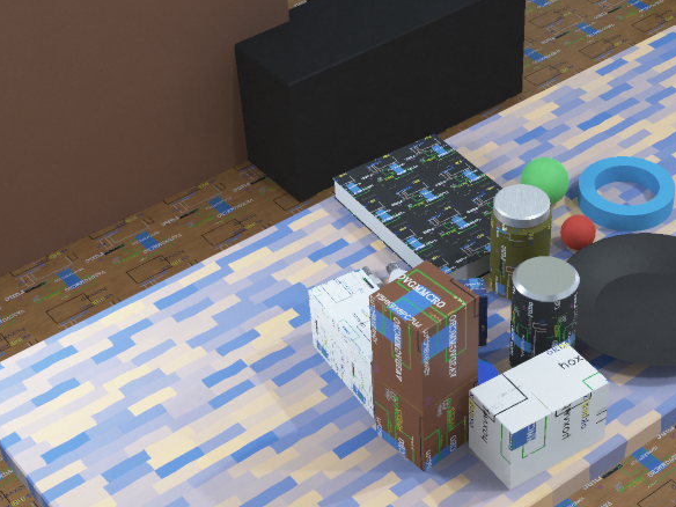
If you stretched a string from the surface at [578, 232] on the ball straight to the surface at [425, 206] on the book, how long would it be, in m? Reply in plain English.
About 0.18 m.

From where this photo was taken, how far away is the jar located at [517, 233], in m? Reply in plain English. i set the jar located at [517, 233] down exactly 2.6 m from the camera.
The depth is 2.6 m.

